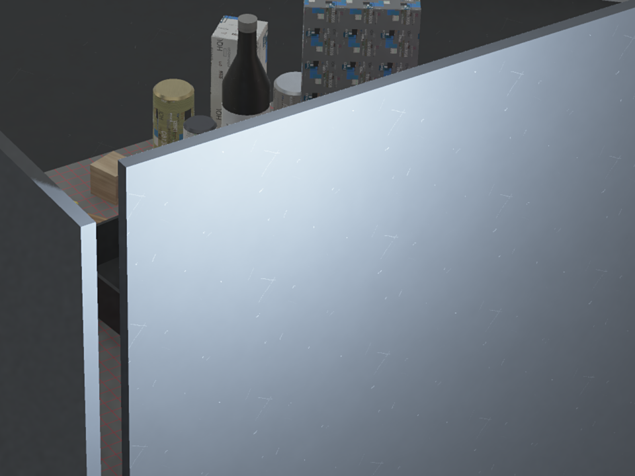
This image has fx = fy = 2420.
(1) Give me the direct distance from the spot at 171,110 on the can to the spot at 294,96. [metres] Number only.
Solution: 0.2
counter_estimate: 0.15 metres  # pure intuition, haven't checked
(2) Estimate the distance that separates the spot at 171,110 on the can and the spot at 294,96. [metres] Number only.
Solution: 0.2
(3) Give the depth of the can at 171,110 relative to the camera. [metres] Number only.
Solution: 3.87
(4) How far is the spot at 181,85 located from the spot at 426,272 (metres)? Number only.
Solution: 0.8
